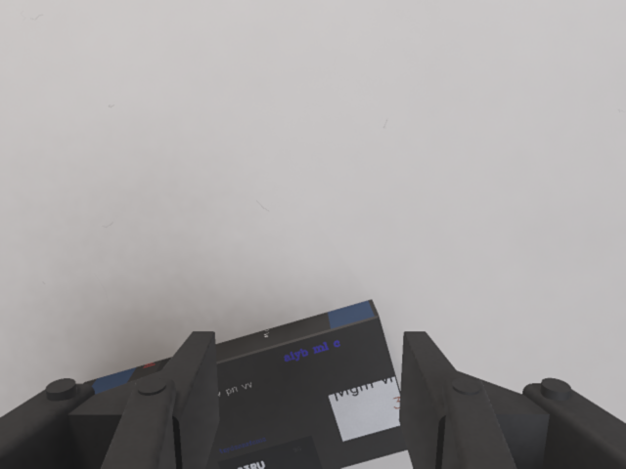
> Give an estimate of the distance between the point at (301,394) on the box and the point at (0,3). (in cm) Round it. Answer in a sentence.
Measured in 3D, the distance from the point at (301,394) on the box to the point at (0,3) is 22 centimeters.
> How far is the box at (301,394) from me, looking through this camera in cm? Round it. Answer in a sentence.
In camera coordinates, the box at (301,394) has a depth of 23 centimeters.
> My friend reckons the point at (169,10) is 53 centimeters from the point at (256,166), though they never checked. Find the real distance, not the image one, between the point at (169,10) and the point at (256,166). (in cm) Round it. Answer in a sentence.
Measured in 3D, the distance from the point at (169,10) to the point at (256,166) is 8 centimeters.
